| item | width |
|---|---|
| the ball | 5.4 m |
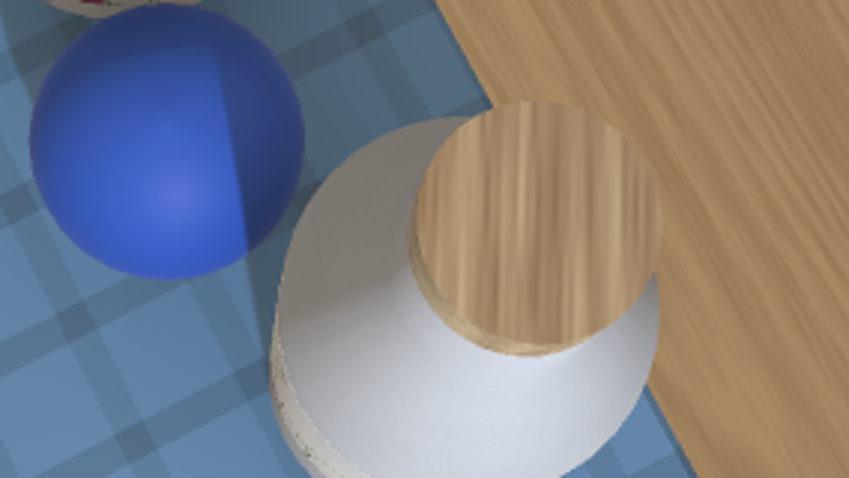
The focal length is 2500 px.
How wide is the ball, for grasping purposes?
About 5.4 cm, going by the photo. Is 5.4 m a typo?

